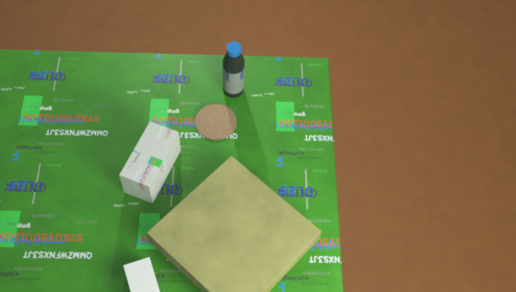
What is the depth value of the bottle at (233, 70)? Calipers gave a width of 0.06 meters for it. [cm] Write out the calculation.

Actual span ~ 6.0 cm (as stated)
Opposite edges: (223, 69), (244, 69)
Apparent span = 244 - 223 = 21 px
Focal length ~ 680 px
Distance from the camera = focal length * actual span / apparent span = 680 * 6.0 / 21 = 194.3 cm
